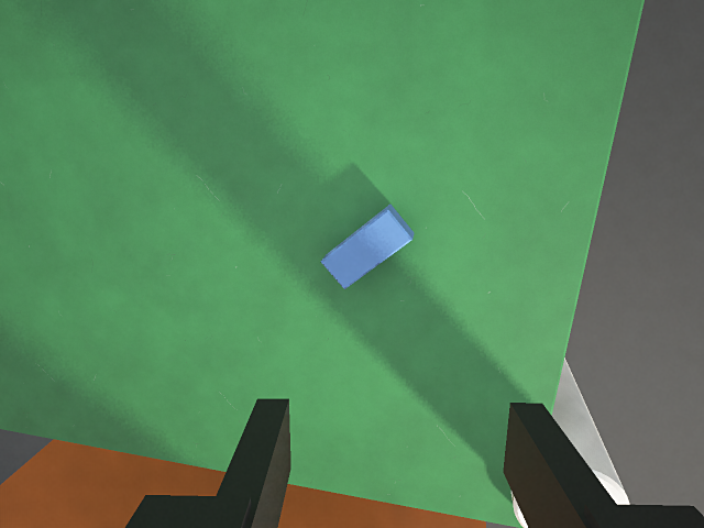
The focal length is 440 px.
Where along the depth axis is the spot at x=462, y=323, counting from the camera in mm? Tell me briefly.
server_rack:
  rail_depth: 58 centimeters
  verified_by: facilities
About 350 millimeters from the camera.
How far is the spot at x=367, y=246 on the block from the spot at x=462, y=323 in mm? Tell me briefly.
My estimate is 100 millimeters.
